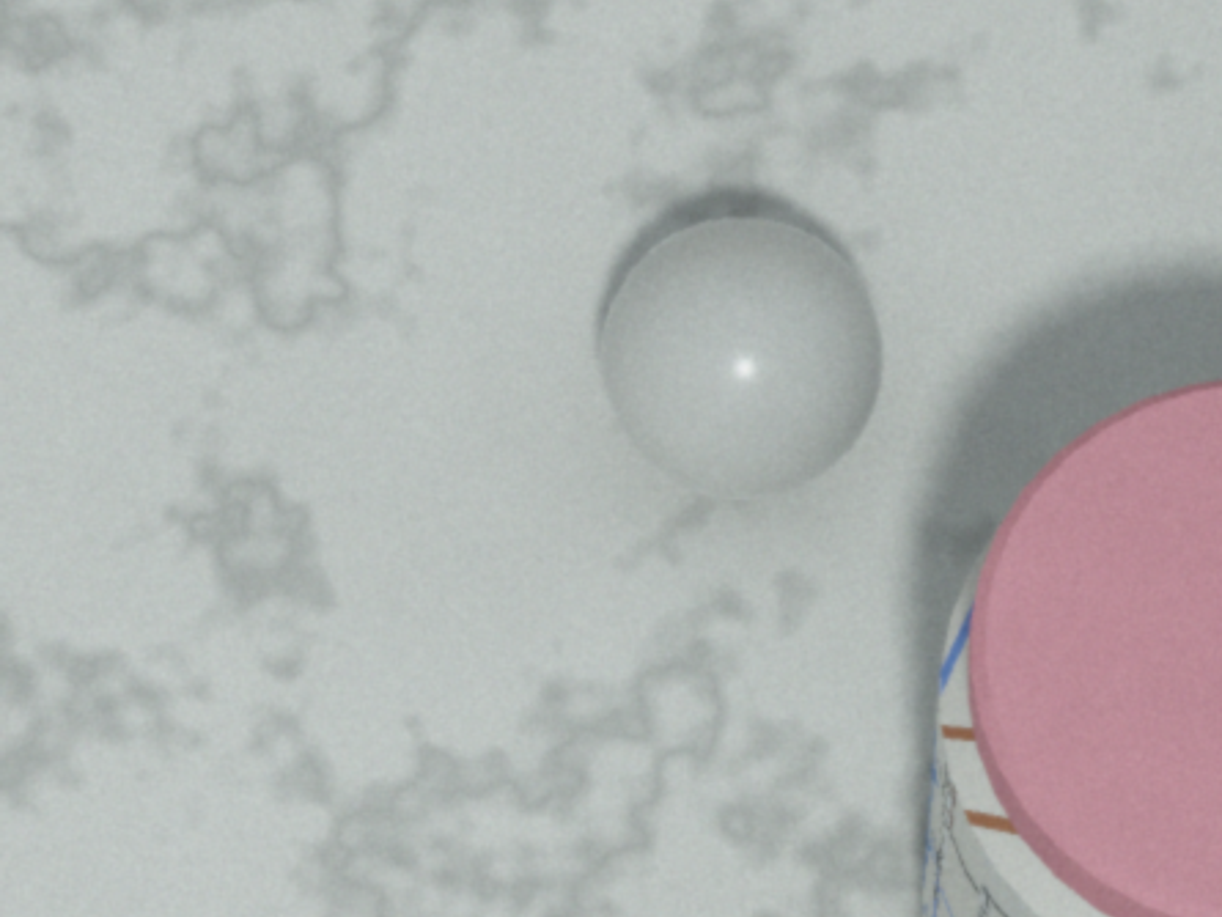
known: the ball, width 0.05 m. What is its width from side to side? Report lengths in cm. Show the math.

Physical size ≈ 5.0 cm (given)
There's nothing to calculate: the width is 5.0 cm.
